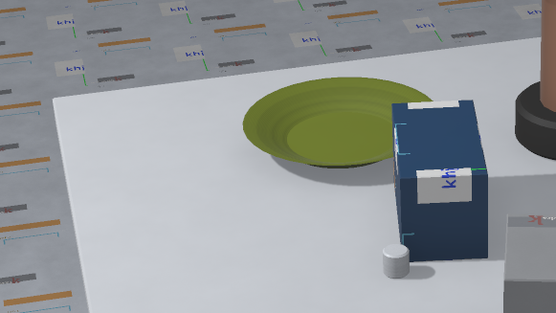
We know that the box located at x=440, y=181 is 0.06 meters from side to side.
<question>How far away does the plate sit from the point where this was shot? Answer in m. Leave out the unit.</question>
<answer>1.36</answer>
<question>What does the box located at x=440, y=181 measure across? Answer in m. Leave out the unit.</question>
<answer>0.06</answer>
